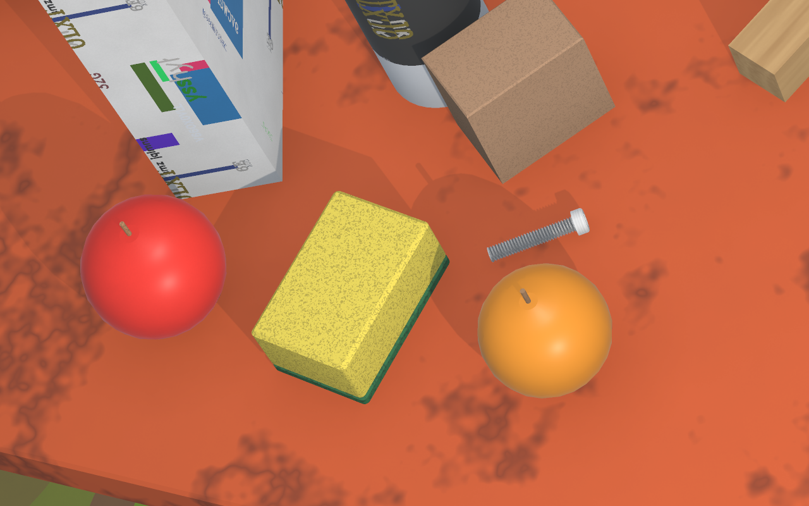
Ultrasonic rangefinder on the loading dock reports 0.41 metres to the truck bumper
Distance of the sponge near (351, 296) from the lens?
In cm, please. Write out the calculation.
Real size ≈ 9.3 cm
Endpoints: (302, 379), (399, 212)
Size in the image = √((399 - 302)² + (379 - 212)²) = 193 px
Focal length ≈ 3490 px
Depth = focal length · real size / size in the image = 3490 · 9.3 / 193 = 168.2 cm
